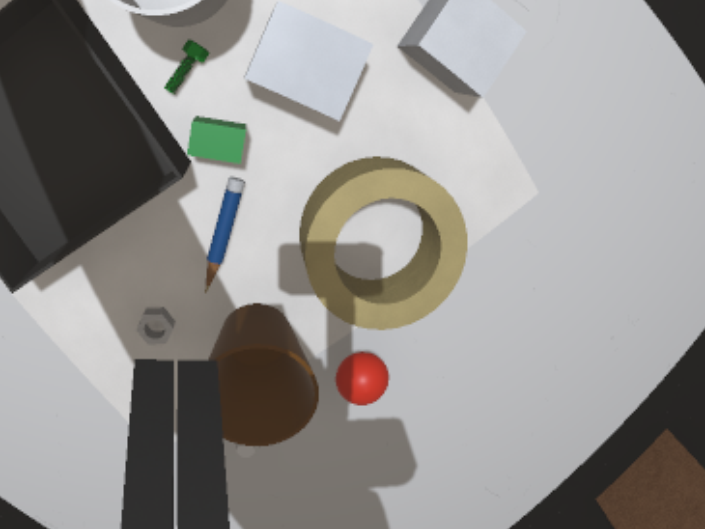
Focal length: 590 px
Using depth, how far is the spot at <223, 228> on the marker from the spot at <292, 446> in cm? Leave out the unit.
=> 21.3
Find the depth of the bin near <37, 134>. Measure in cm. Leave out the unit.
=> 37.8
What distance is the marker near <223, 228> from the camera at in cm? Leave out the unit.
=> 41.8
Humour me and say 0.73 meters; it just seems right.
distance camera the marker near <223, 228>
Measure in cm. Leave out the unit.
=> 41.8
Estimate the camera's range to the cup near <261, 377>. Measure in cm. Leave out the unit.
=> 45.5
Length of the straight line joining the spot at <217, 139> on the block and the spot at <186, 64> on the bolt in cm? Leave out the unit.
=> 6
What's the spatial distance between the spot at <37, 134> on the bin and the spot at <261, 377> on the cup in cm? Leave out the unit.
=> 25.5
